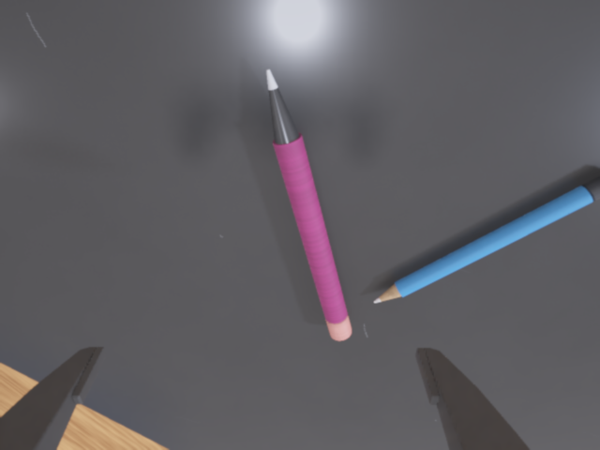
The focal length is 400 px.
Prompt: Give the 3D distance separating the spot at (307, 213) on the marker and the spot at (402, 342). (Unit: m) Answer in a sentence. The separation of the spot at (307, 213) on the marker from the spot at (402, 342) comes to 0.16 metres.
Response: That's given as 0.16 metres.

